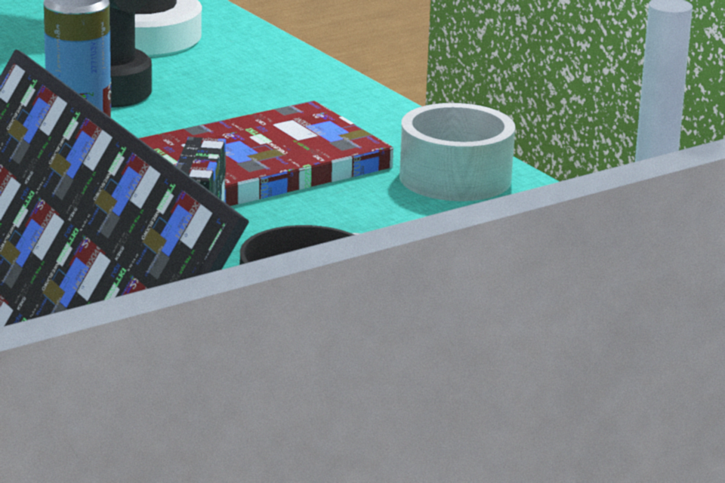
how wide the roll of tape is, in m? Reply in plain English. It measures about 0.09 meters.
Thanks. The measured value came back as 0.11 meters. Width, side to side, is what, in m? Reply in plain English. 0.11 meters
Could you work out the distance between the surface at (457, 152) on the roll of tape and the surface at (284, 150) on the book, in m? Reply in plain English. 0.18 meters
